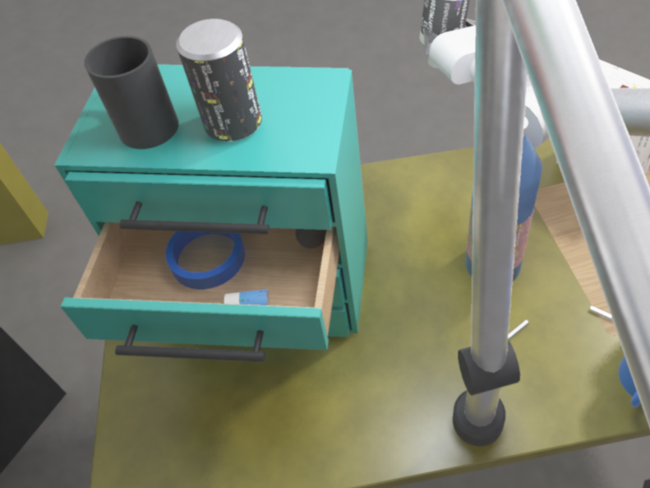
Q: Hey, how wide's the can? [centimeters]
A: 6.3 centimeters
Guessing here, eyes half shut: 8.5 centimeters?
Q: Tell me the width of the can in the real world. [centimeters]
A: 6.3 centimeters
